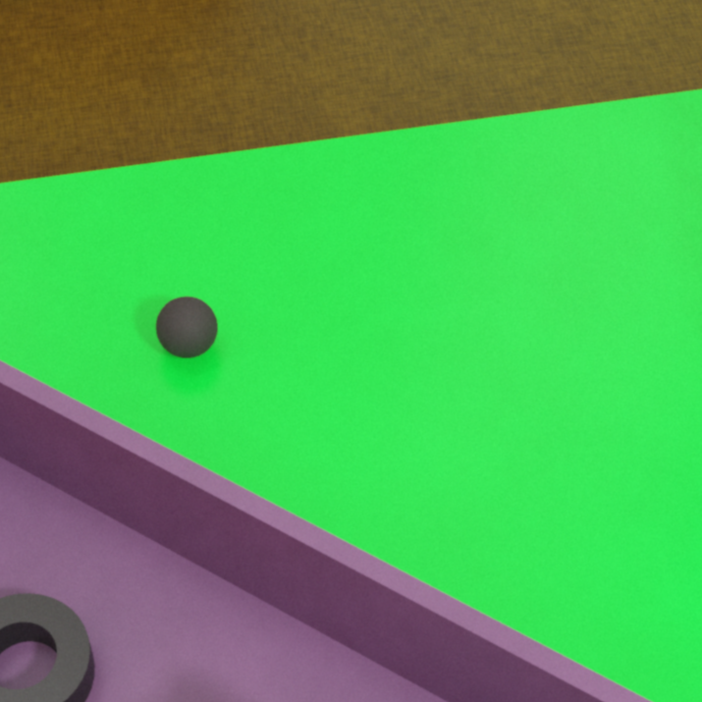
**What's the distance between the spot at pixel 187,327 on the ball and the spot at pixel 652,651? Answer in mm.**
That's roughly 271mm.

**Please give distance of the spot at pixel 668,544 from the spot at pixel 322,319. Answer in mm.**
I get 211mm.

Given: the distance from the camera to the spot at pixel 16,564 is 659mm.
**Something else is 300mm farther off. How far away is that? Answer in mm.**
That would be 959mm.

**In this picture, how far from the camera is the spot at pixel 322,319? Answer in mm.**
That's 749mm.

